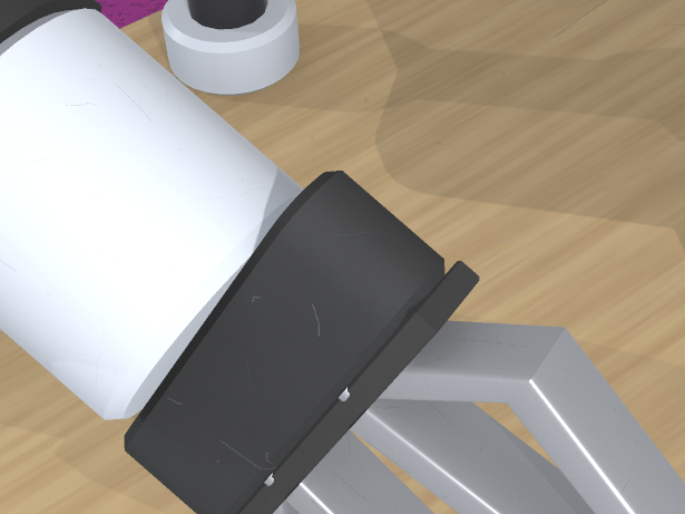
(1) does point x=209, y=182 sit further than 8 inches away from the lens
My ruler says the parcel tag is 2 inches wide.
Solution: Yes
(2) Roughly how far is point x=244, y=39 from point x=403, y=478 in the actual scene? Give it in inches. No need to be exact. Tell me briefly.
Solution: Approximately 11 inches.
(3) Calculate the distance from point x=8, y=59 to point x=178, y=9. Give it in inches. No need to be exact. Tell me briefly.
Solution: Just about 18 inches.
